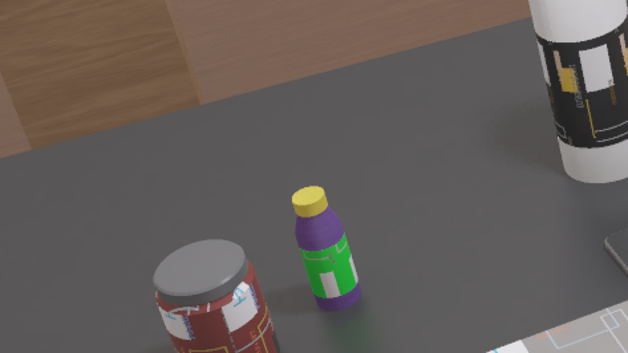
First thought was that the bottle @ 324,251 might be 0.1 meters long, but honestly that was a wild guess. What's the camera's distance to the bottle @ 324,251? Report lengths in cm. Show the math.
Physical size ≈ 12.0 cm
Edges: (305, 187), (342, 308)
Apparent size = √((342 − 305)² + (308 − 187)²) = 127 px
Focal length ≈ 1890 px
Depth = focal length × physical size / apparent size = 1890 × 12.0 / 127 = 178.6 cm
